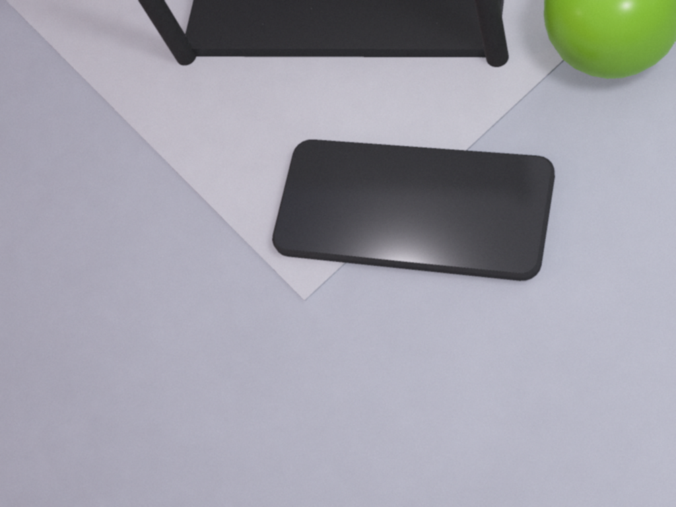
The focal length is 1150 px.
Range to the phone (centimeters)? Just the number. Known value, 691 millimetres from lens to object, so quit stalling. 69.1
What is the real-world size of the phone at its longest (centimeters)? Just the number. 16.5
